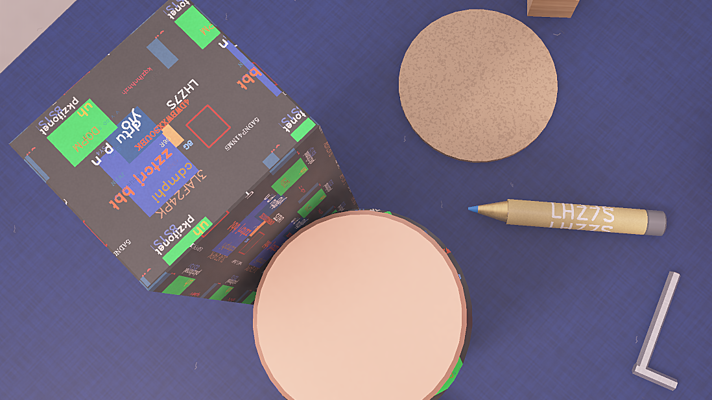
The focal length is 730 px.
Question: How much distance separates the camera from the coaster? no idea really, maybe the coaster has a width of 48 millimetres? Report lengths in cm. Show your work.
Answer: Actual span ≈ 9.4 cm
Opposite edges: (399, 85), (557, 85)
Span in the image = 557 - 399 = 158 px
Depth = focal length × actual span / span in the image = 730 × 9.4 / 158 = 43.4 cm
